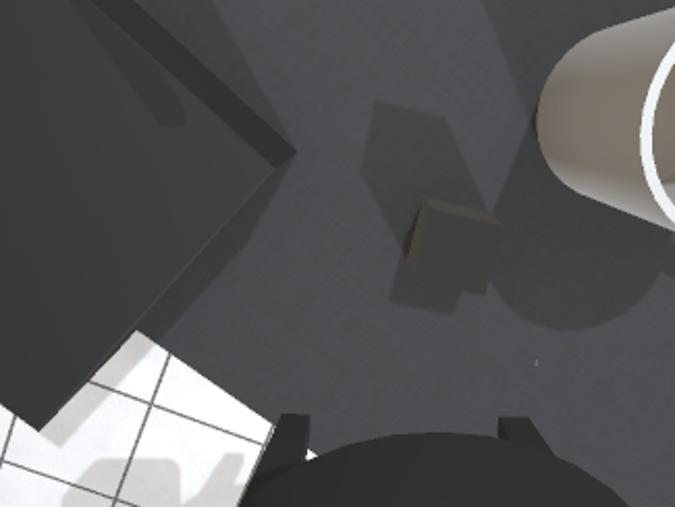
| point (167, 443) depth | 0.268 m. |
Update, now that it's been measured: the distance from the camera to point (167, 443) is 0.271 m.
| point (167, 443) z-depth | 0.271 m. |
